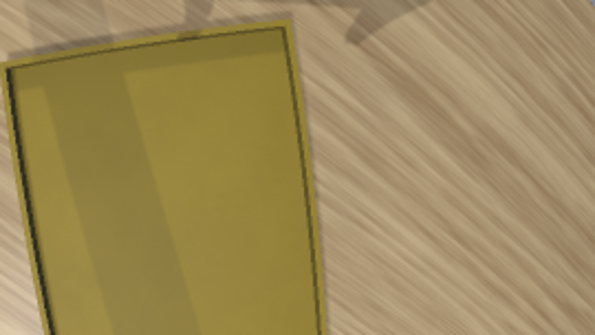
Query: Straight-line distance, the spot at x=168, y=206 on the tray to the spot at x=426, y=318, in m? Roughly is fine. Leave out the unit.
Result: 0.22
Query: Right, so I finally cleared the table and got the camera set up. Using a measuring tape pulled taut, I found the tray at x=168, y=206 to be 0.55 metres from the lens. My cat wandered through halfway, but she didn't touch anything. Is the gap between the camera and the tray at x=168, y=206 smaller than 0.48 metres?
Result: no
